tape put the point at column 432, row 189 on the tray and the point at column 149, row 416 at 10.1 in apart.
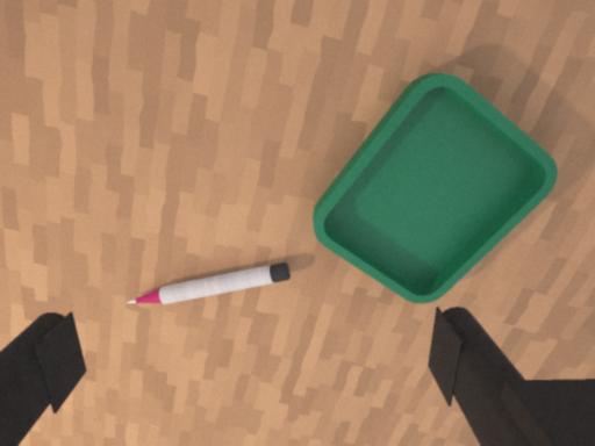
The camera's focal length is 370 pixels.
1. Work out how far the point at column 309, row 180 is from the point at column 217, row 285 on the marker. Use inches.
approx. 3.2 in
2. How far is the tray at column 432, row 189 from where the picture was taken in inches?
approx. 7.8 in
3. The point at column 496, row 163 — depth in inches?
approx. 7.5 in
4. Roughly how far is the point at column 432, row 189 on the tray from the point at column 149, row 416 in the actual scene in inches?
10.1 in
